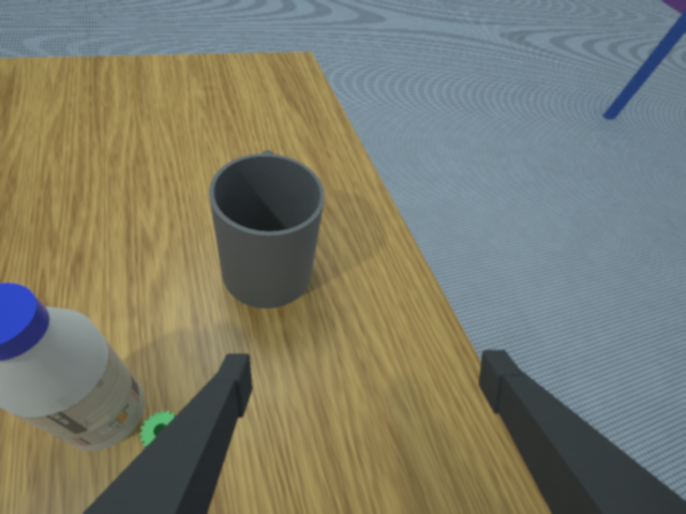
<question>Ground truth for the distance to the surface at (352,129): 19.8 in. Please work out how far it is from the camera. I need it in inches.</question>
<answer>19.8 in.</answer>
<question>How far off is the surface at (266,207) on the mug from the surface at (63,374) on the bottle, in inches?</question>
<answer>About 7.9 in.</answer>
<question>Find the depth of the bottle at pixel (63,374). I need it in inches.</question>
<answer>About 7.3 in.</answer>
